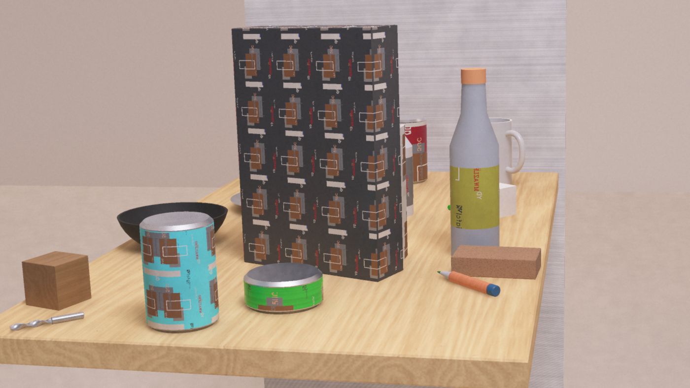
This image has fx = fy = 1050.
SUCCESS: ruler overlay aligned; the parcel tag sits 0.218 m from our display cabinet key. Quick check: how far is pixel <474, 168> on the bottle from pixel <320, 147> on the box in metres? 0.189
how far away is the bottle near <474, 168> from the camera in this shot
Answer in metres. 1.256
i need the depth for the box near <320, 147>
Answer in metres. 1.213
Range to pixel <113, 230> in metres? 5.303
